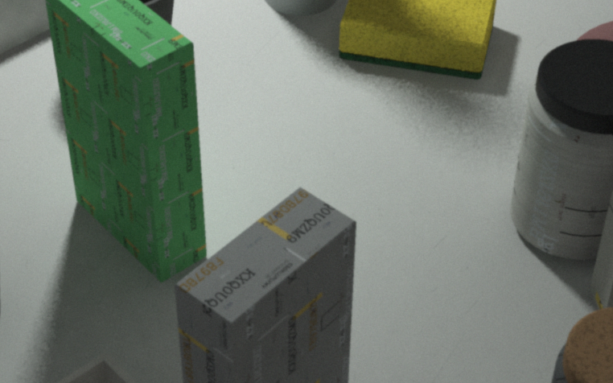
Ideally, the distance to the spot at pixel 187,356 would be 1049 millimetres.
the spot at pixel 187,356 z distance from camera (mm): 666
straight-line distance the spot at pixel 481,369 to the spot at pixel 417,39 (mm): 282
